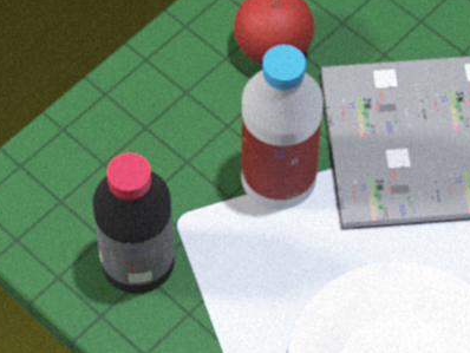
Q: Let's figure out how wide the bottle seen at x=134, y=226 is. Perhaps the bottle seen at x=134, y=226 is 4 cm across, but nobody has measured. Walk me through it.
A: Depth ≈ 119.2 cm
Edges: (95, 226), (172, 220)
Span in the image = √((172 − 95)² + (226 − 220)²) = 77 px
Focal length ≈ 1680 px
Actual span = depth × span in the image ÷ focal length = 119.2 × 77 ÷ 1680 = 5.5 cm
